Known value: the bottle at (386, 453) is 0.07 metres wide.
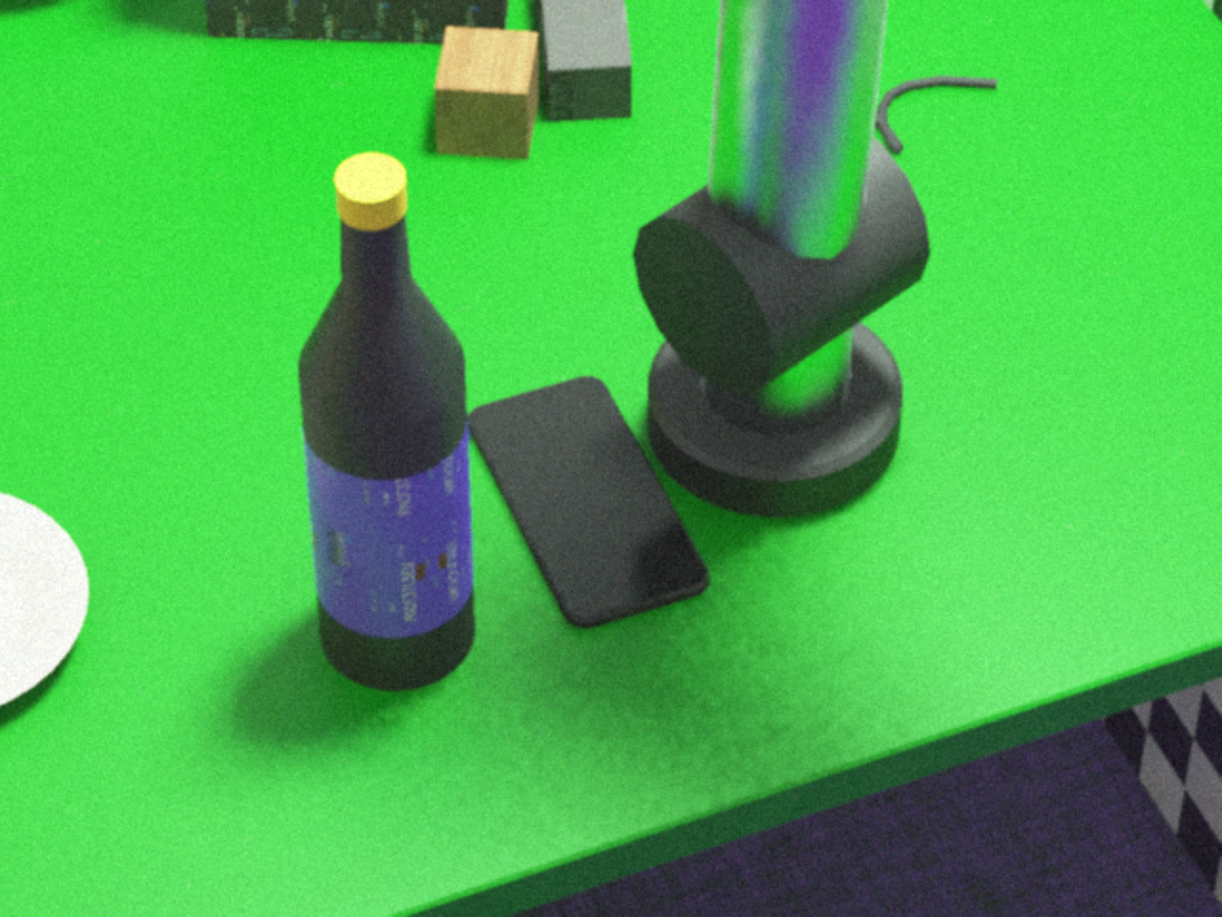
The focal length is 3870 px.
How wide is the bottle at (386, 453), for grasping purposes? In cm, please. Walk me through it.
True size ≈ 7.0 cm (your figure)
Answer: 7.0 cm
